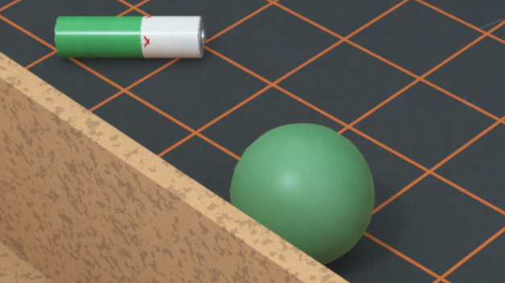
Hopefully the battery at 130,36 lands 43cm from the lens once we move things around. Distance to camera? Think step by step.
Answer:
True span ≈ 1.4 cm
Edges: (130, 16), (130, 56)
Apparent span = 56 − 16 = 40 px
Focal length ≈ 1680 px
Distance = focal length × true span ÷ apparent span = 1680 × 1.4 ÷ 40 = 58.8 cm
